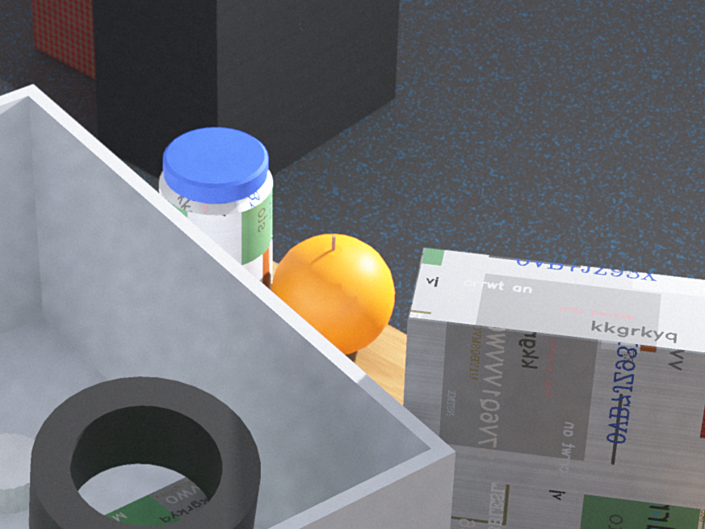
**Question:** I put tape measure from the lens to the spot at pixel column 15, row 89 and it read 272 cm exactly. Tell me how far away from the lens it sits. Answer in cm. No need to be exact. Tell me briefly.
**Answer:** You said it's 272 cm.

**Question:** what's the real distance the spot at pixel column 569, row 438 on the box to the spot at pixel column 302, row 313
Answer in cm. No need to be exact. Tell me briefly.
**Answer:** Straight line: 27 cm.

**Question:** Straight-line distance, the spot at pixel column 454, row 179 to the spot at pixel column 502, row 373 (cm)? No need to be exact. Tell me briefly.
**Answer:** I get 153 cm.

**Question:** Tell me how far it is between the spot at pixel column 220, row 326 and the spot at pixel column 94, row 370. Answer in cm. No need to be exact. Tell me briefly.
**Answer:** I get 17 cm.

